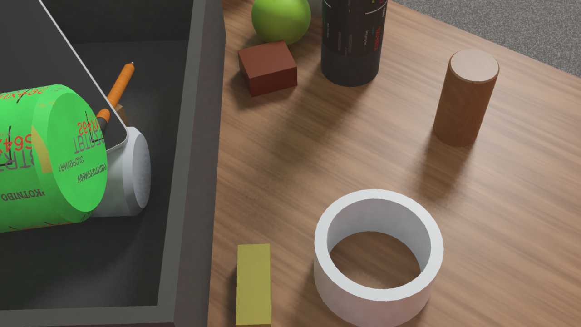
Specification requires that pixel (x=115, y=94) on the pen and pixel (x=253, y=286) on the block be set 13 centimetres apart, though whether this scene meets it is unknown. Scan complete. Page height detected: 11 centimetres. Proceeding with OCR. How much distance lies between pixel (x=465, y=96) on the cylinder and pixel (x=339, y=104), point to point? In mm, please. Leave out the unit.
131
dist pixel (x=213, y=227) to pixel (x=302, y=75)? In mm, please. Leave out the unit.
197
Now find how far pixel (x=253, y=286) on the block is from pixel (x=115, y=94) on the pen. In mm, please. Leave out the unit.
190
